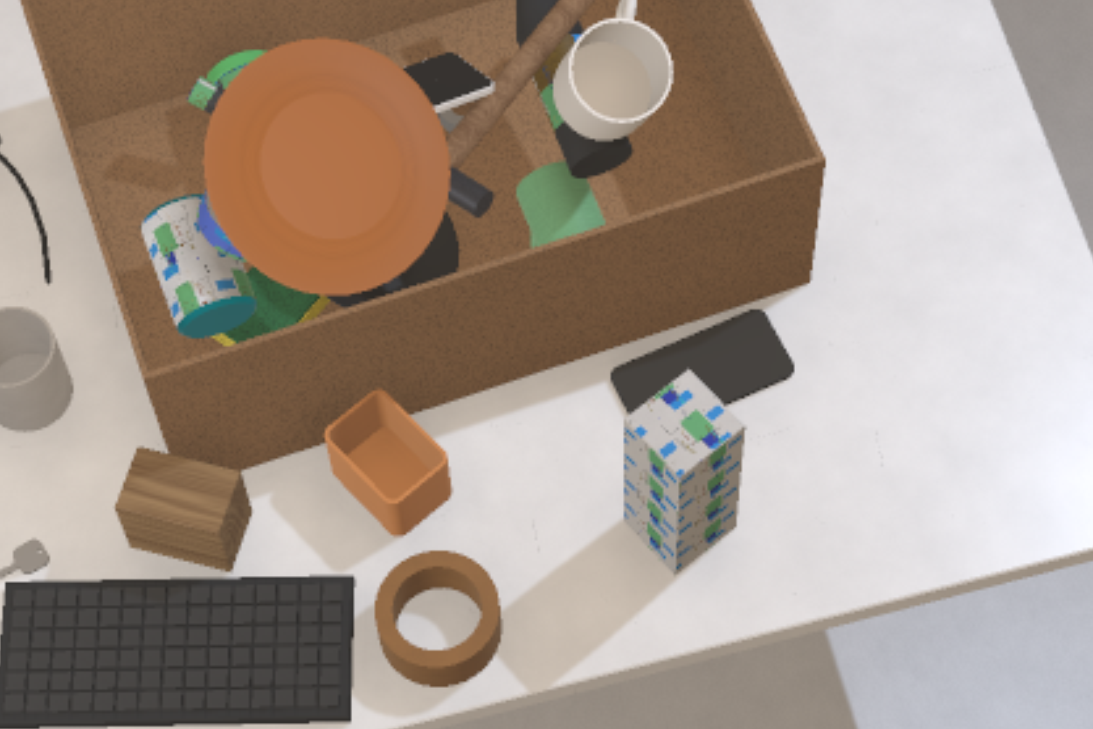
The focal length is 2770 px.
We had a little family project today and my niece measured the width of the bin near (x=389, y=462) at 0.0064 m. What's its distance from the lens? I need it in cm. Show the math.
0.0064 m can't be right, so I'll go by the picture.
True span ≈ 11.5 cm
Endpoints: (341, 416), (434, 509)
Span in pixels = √((434 - 341)² + (509 - 416)²) = 132 px
Depth = focal length × true span / span in pixels = 2770 × 11.5 / 132 = 241.3 cm
